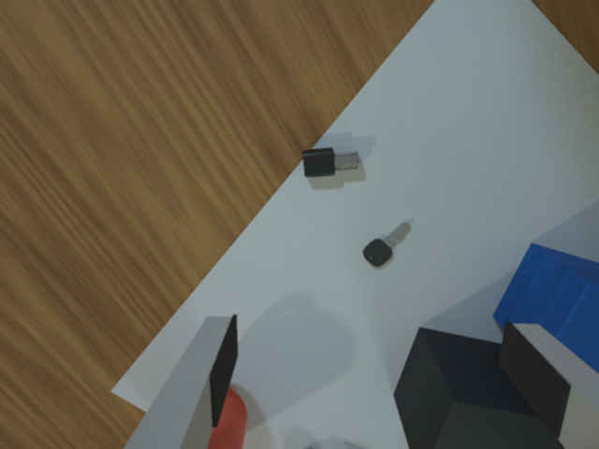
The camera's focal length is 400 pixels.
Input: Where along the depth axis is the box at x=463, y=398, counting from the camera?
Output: About 24.1 centimetres.
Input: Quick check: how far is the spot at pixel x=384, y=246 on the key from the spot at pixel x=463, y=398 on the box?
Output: About 10.5 centimetres.
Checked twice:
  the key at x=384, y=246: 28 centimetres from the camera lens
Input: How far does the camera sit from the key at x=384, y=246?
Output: 28 centimetres.
